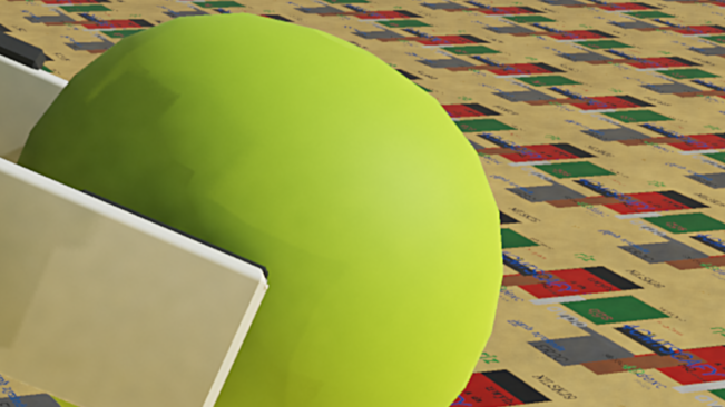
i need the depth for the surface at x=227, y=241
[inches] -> 8.4 in
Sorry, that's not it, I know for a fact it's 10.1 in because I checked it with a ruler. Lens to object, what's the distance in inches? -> 10.1 in
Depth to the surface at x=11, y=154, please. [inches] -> 12.9 in
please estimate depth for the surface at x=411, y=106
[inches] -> 10.9 in
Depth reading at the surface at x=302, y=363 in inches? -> 10.2 in
